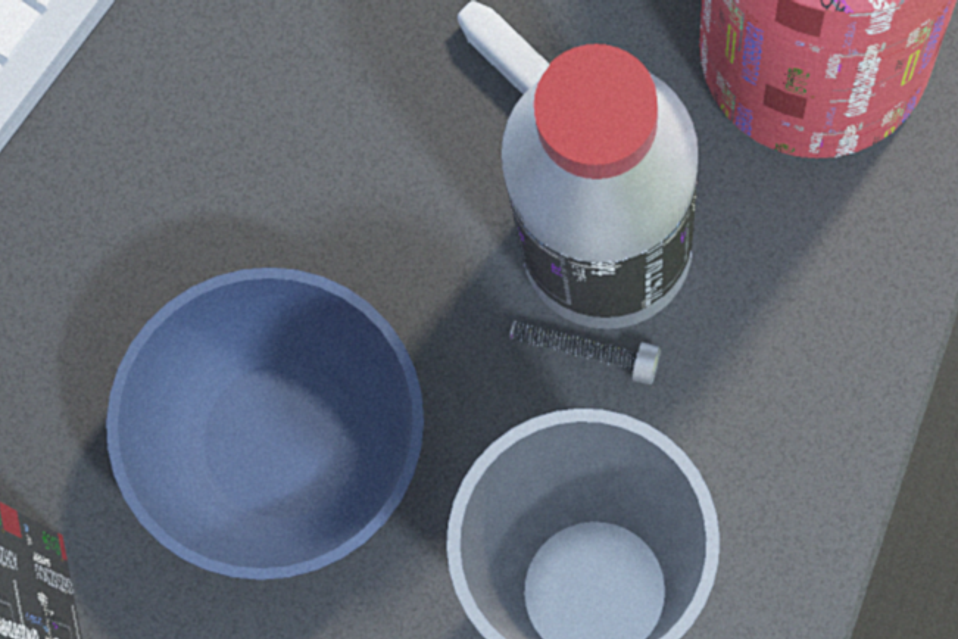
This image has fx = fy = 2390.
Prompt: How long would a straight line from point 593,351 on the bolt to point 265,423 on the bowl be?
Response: About 9.8 cm

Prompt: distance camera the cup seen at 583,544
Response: About 69.2 cm

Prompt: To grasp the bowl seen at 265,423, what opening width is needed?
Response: About 8.7 cm

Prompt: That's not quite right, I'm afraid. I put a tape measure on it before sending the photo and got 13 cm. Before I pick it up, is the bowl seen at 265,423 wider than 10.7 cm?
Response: Yep

